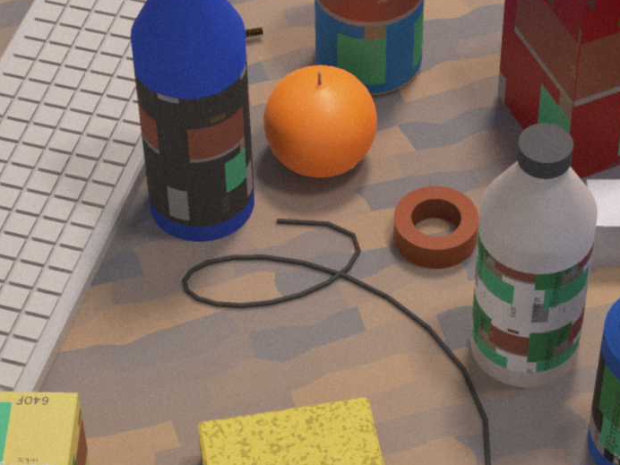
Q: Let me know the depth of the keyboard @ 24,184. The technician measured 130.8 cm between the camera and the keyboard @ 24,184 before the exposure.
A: It's 130.8 cm away.
